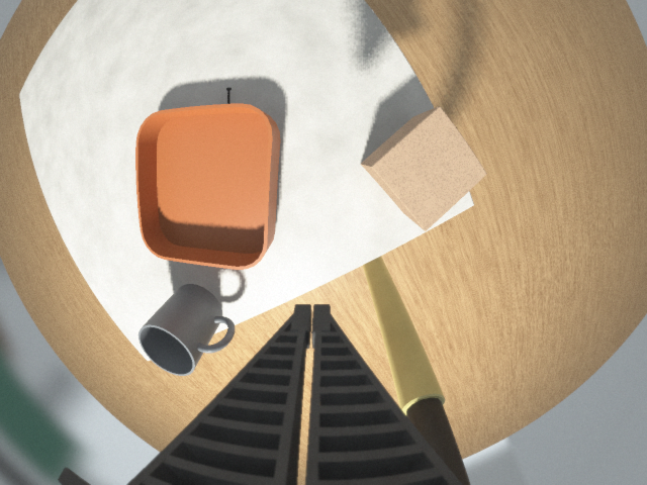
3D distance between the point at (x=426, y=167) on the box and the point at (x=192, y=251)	28 centimetres
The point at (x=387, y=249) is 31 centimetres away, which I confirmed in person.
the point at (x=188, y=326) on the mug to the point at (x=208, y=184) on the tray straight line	18 centimetres
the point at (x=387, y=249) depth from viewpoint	31 centimetres
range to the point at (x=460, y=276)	137 centimetres
